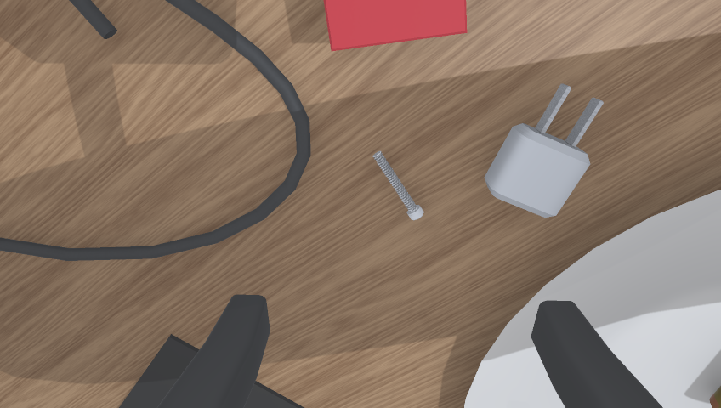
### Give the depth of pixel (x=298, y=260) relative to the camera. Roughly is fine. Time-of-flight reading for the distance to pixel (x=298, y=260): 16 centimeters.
16 centimeters

